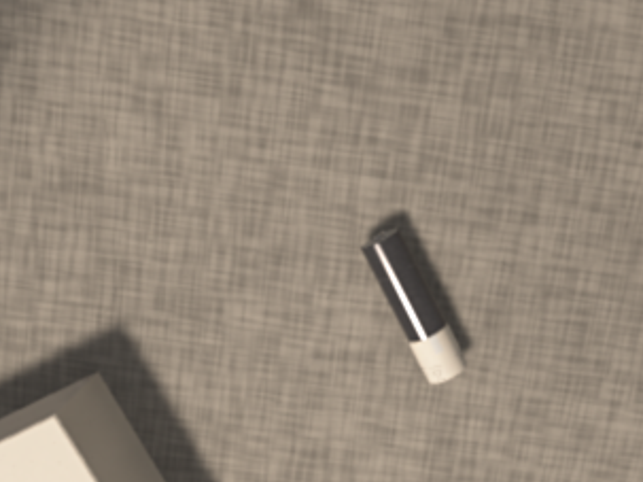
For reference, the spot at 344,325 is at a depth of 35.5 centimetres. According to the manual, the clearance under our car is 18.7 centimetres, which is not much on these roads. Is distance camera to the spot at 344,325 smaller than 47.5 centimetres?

Yes.

